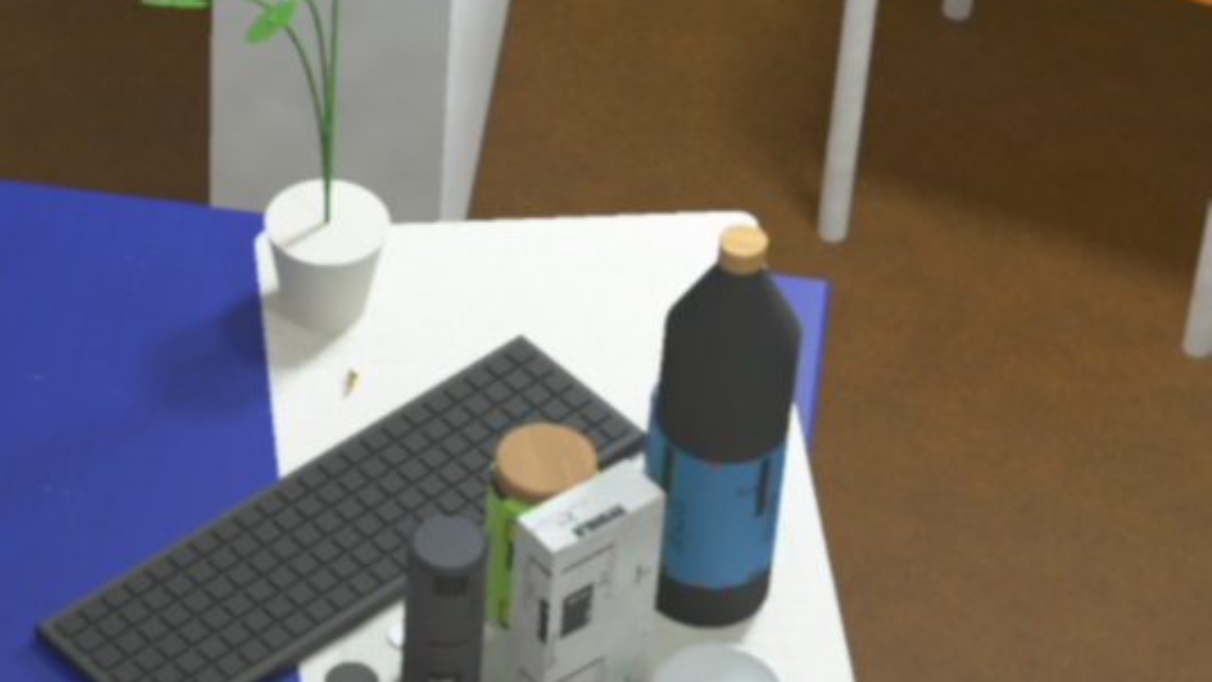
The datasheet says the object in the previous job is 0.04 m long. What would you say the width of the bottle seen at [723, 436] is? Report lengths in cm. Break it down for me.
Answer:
Distance from the camera ~ 318.8 cm
Edges: (656, 417), (789, 434)
Apparent span = sqrt((789 - 656)**2 + (434 - 417)**2) = 134 px
Focal length ~ 4980 px
Real span = distance from the camera * apparent span / focal length = 318.8 * 134 / 4980 = 8.6 cm
